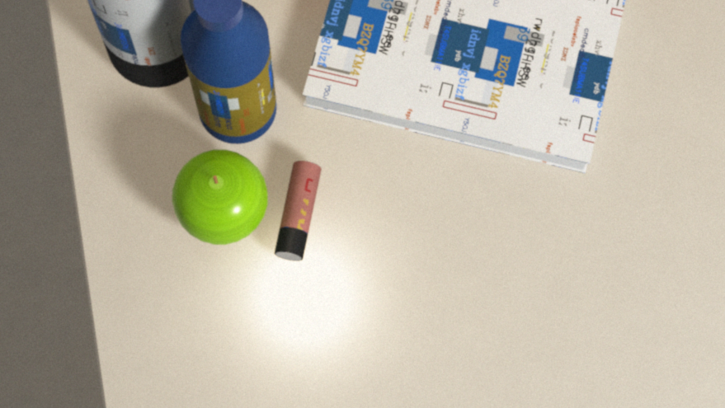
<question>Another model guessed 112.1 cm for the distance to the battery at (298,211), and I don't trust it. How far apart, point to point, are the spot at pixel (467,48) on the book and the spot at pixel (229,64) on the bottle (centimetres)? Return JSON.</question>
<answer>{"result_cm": 20.7}</answer>
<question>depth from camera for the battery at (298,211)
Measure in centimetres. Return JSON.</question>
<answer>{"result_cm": 97.9}</answer>
